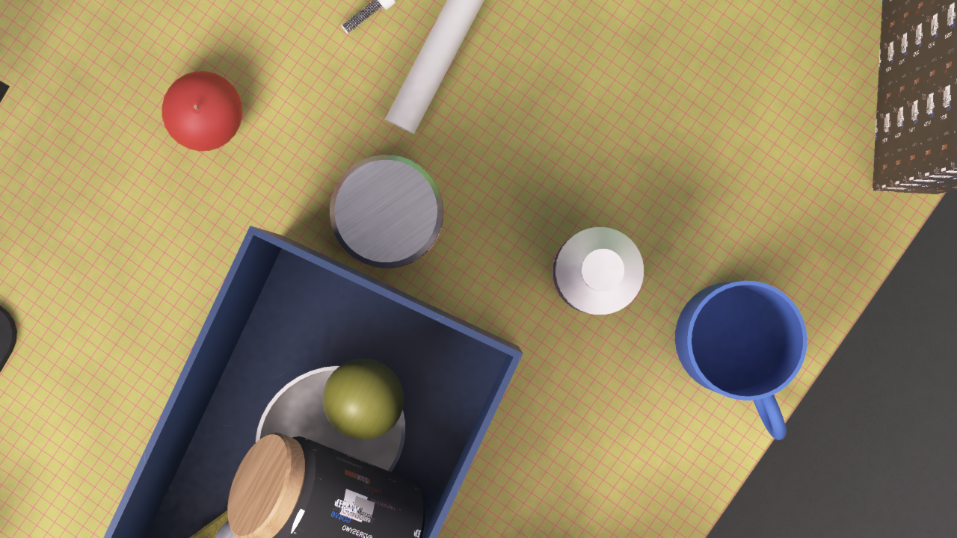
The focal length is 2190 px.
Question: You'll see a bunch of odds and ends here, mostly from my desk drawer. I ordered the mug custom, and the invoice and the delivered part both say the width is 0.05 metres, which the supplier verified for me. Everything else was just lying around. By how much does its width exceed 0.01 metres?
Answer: 0.04 metres

